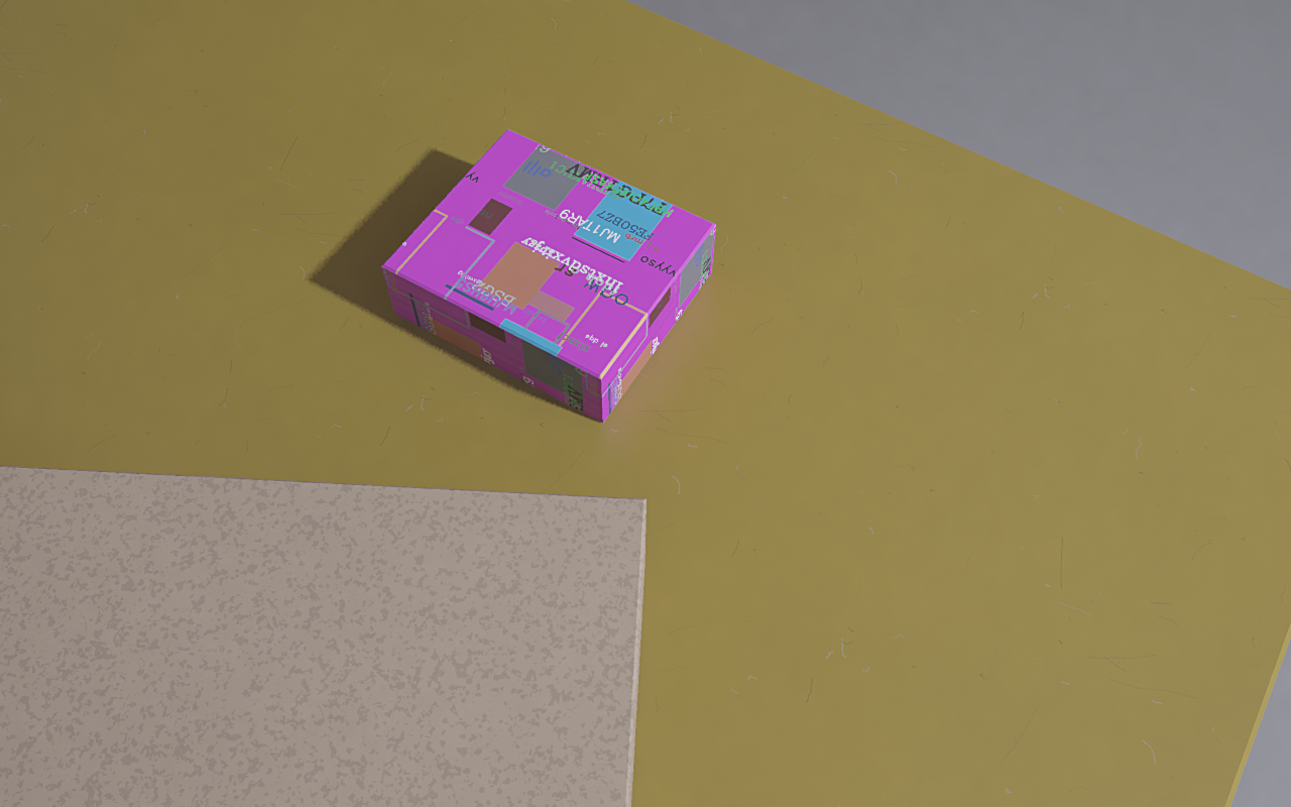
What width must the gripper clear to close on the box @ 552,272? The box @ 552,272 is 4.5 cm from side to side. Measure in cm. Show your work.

Physical size = 4.5 cm (as stated)
Answer: 4.5 cm
